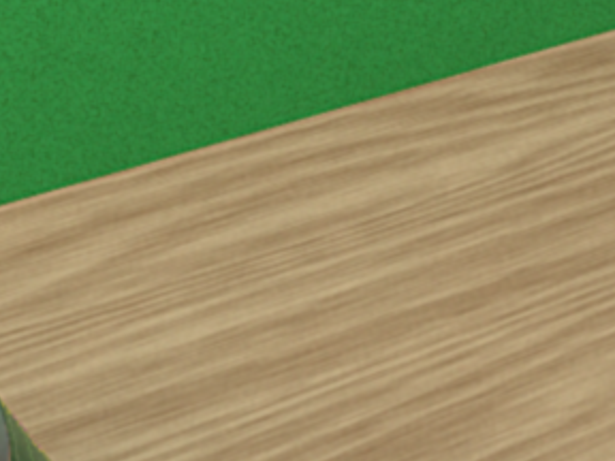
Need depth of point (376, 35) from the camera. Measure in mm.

Looks like 742 mm.

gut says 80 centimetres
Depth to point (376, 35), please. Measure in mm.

Its depth is about 742 mm.

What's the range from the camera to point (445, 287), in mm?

Looks like 278 mm.

